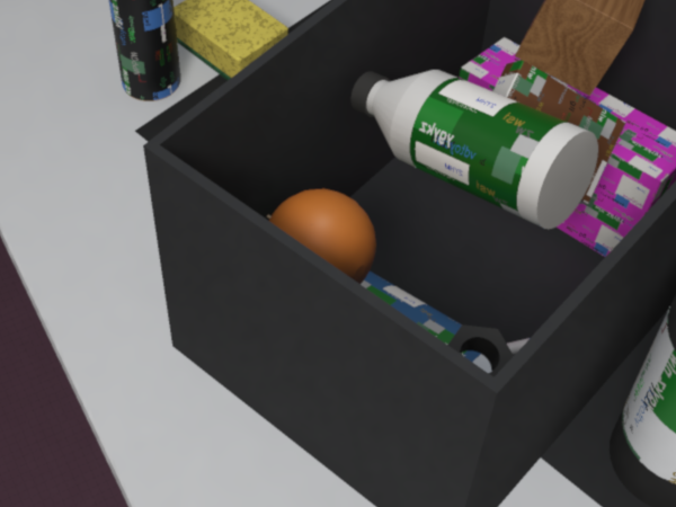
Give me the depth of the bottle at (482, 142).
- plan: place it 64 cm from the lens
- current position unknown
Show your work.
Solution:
Real size ≈ 6.5 cm
Edges: (451, 183), (490, 91)
Size in the image = √((490 - 451)² + (183 - 91)²) = 100 px
Focal length ≈ 1160 px
Depth = focal length × real size / size in the image = 1160 × 6.5 / 100 = 75.4 cm
